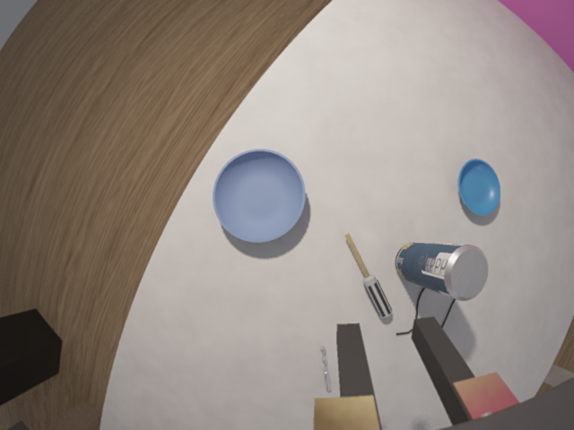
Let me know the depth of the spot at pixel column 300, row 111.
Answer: About 0.345 m
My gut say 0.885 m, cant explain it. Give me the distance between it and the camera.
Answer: About 0.345 m
